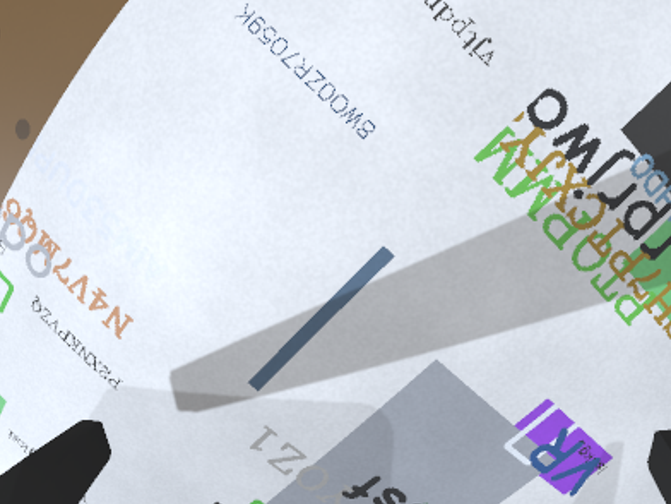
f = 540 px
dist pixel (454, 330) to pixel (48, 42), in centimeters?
about 8.5cm
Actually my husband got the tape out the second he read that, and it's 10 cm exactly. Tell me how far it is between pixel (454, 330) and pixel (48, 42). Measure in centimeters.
10cm
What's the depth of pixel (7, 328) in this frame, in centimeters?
about 11.7cm
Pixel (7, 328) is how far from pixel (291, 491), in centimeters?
about 7.9cm
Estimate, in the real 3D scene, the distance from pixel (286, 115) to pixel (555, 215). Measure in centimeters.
about 5.1cm
